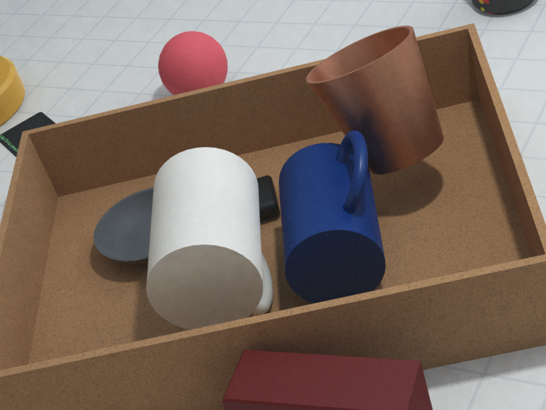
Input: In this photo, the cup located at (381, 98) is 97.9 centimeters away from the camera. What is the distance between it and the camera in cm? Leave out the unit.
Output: 97.9
